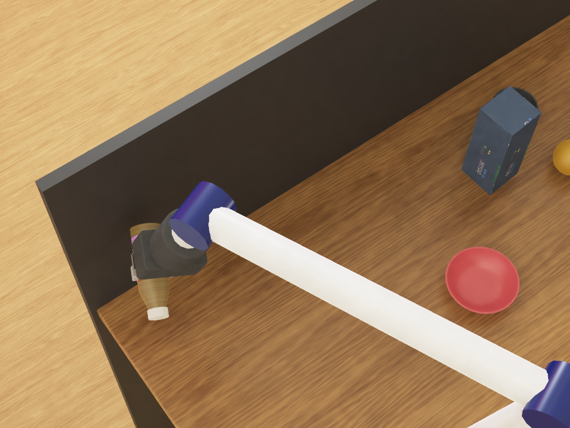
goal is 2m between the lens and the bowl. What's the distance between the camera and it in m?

Around 1.66m.

